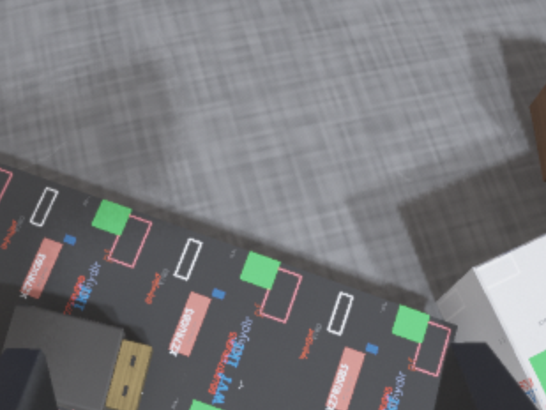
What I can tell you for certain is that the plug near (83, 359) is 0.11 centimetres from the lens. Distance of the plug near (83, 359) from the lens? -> It looks closer to 23 centimetres, so I'd double-check that 0.11 centimetres.
